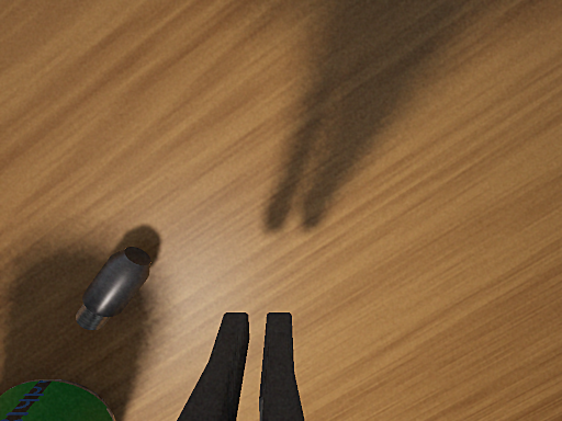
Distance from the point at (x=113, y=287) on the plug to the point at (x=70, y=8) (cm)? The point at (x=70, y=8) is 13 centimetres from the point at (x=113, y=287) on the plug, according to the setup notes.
13 centimetres
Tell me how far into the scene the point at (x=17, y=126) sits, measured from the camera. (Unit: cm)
14 centimetres
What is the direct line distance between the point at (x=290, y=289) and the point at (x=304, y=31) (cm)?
13.8 centimetres
